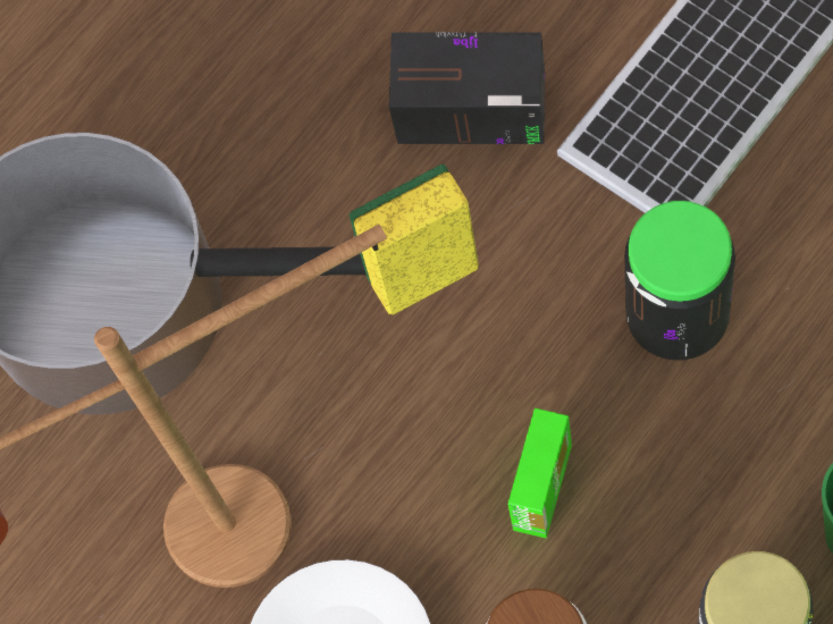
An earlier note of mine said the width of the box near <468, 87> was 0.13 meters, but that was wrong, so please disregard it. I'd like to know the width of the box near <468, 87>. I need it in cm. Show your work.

Distance from the camera ≈ 179.3 cm
Endpoints: (389, 87), (544, 87)
Size in the image = 544 − 389 = 155 px
Focal length ≈ 2170 px
True size = distance from the camera × size in the image ÷ focal length = 179.3 × 155 ÷ 2170 = 12.8 cm
